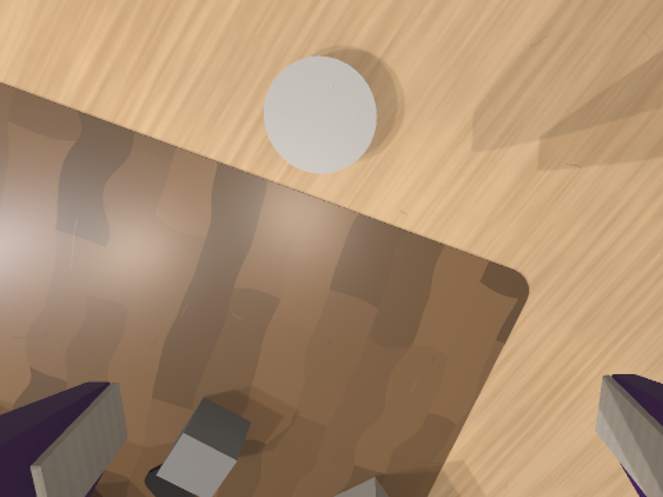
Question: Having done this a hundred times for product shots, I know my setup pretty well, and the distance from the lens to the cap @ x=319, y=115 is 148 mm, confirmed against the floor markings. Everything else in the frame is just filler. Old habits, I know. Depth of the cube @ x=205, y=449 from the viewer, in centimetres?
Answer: around 17.1cm

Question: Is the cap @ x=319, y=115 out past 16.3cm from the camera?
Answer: no

